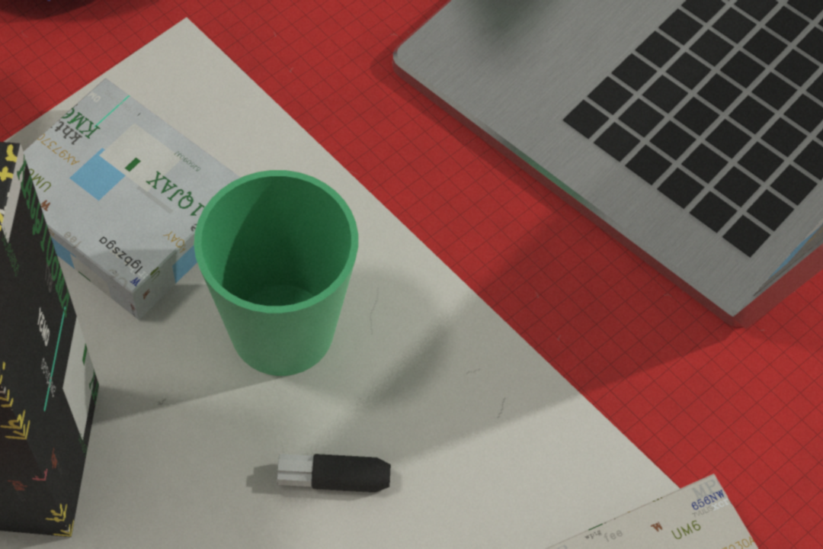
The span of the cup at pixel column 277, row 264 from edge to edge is 2.5 in.
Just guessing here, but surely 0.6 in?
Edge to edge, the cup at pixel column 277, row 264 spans 2.5 in.
